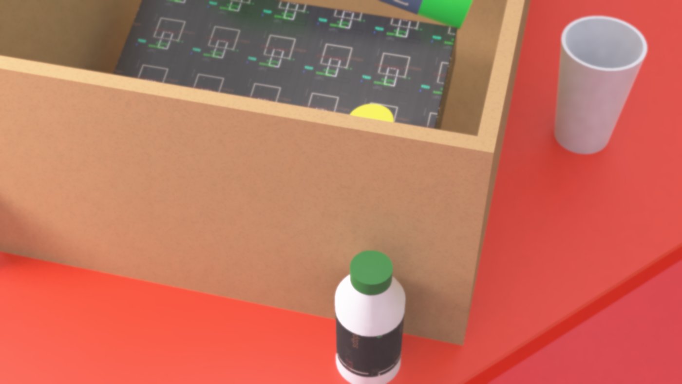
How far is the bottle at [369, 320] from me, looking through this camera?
approx. 0.706 metres

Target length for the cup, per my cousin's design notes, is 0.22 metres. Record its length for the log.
approx. 0.124 metres

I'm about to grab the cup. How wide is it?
approx. 0.064 metres

